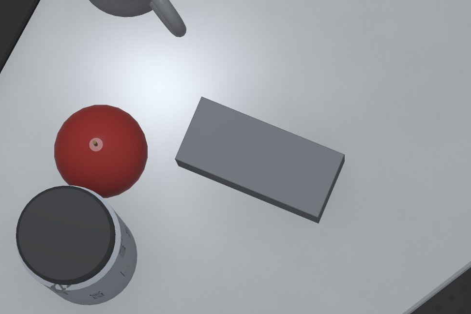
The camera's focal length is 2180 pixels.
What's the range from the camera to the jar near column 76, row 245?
Looks like 1.38 m.

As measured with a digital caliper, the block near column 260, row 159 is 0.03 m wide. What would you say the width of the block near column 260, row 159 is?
0.03 m

